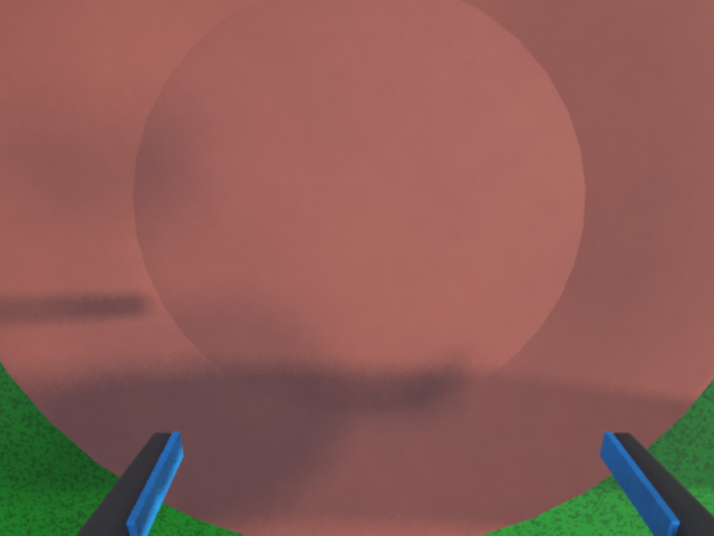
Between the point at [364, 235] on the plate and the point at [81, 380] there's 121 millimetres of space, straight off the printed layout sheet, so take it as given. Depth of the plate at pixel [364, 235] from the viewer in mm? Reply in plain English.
It's 182 millimetres away.
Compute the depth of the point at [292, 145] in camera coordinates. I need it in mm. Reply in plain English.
That's 171 millimetres.
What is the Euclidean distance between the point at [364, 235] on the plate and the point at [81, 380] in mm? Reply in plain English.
I'll go with the given 121 millimetres.
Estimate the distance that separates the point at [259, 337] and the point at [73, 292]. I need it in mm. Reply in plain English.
Straight line: 69 millimetres.
